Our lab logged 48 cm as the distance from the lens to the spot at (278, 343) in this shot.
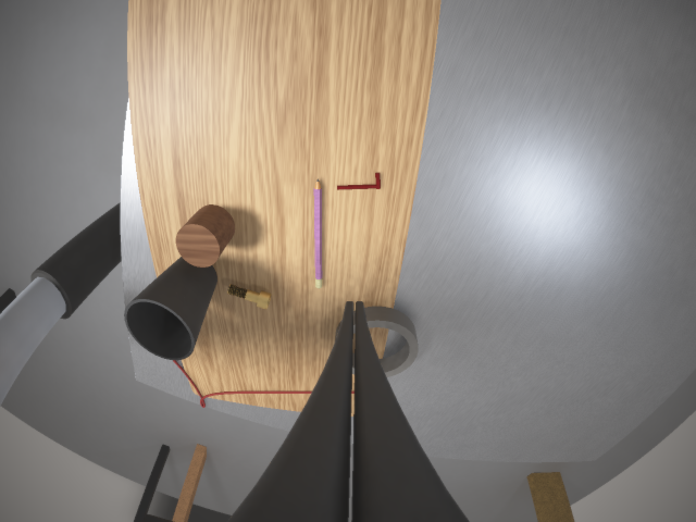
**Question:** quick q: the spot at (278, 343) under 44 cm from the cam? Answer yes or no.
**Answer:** no

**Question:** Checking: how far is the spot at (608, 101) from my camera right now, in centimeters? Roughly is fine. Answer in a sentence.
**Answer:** The camera is 28 cm from the spot at (608, 101).

